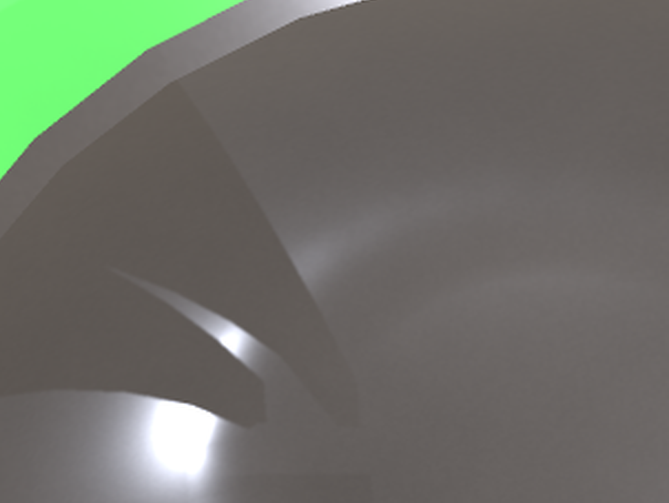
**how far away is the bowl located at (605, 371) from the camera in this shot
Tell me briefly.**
4.7 inches.

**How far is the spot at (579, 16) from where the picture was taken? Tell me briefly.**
Close to 3.3 inches.

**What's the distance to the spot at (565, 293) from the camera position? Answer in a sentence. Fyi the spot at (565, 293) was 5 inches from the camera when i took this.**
That's given as 5 inches.

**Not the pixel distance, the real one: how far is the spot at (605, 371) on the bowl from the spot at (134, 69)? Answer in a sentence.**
I get 2.9 inches.

